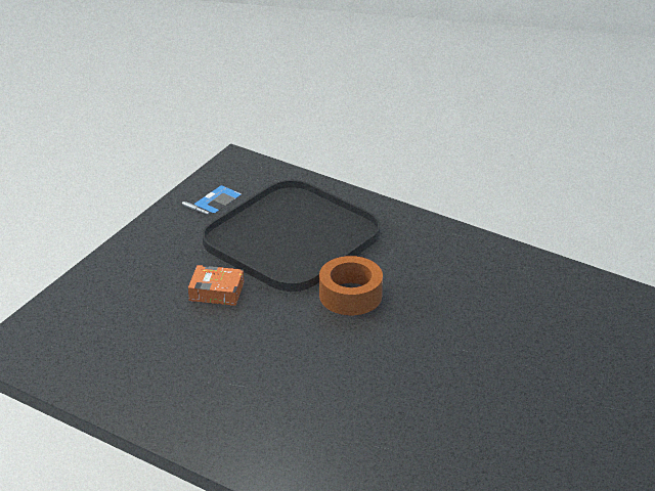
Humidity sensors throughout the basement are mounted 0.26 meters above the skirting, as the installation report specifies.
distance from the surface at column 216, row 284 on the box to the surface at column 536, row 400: 0.62 meters.
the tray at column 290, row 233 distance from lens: 2.6 meters.
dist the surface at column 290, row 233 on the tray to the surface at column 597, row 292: 0.6 meters.
